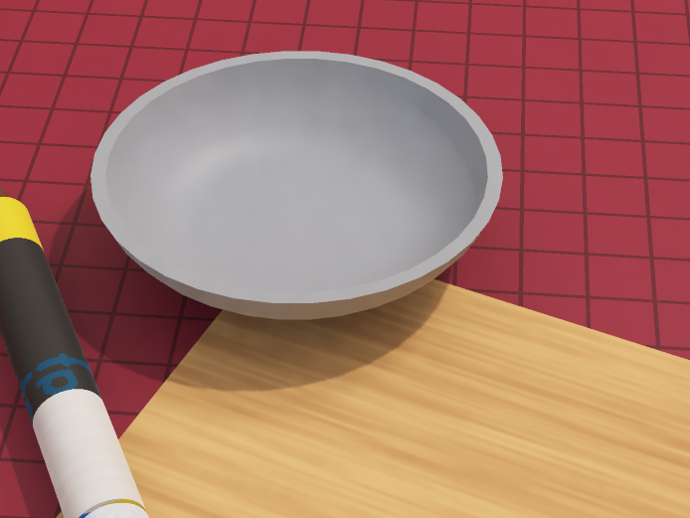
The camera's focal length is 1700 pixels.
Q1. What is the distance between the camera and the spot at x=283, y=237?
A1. It's 351 mm away.

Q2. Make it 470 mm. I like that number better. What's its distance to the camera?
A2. Estimated at 351 mm.

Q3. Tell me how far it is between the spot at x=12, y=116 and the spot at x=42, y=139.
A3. Somewhere around 12 mm.

